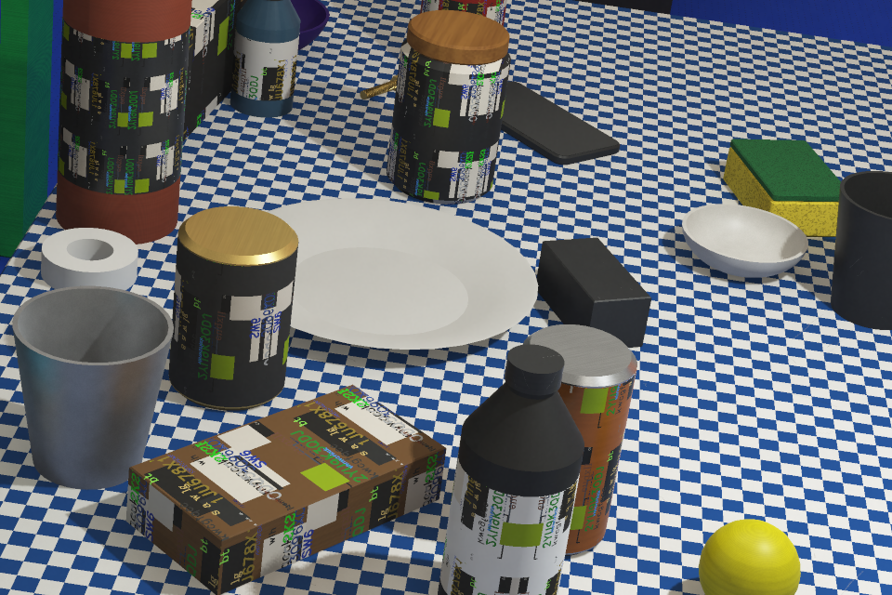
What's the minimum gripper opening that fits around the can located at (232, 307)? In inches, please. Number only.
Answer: 2.9
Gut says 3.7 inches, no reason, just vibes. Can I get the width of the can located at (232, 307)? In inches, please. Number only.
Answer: 2.9
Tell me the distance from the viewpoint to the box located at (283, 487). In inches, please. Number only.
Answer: 45.1
